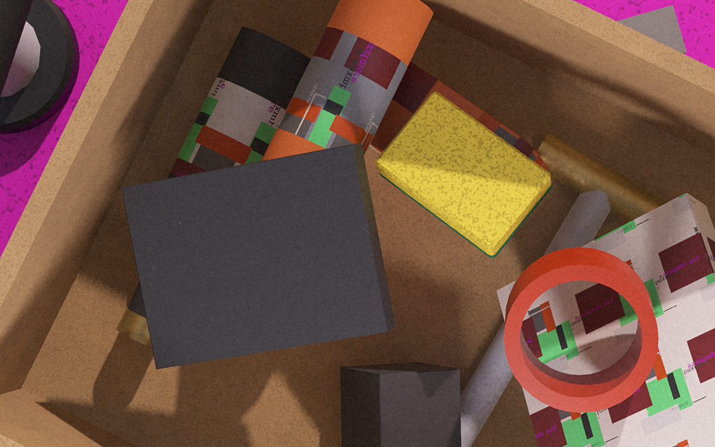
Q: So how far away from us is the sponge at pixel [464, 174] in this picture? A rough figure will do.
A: 114 cm
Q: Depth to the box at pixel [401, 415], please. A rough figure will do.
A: 119 cm
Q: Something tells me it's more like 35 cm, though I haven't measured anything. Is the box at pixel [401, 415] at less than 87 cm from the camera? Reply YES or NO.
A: NO
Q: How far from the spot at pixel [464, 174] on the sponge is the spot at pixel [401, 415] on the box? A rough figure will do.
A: 17 cm
